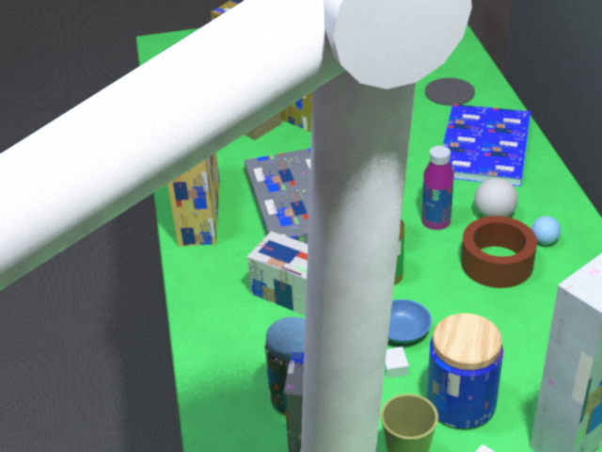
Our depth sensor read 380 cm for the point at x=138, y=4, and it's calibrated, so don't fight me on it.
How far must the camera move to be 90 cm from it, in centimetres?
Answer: 290
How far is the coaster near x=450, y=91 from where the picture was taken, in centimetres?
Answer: 178.2
